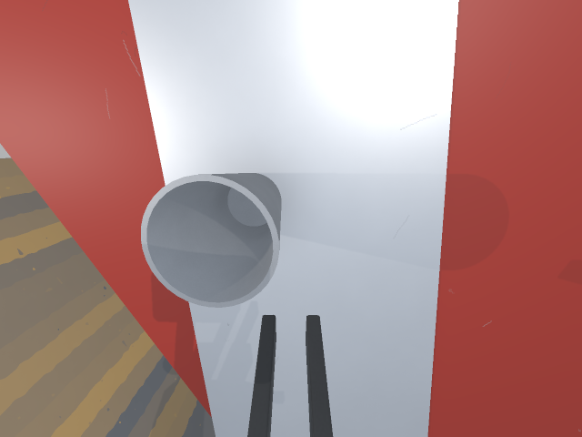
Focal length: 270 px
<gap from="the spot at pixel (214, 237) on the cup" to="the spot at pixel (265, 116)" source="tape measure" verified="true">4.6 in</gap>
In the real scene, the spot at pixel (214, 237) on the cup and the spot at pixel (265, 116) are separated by 4.6 in, point to point.
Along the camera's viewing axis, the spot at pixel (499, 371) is 11.9 in out.
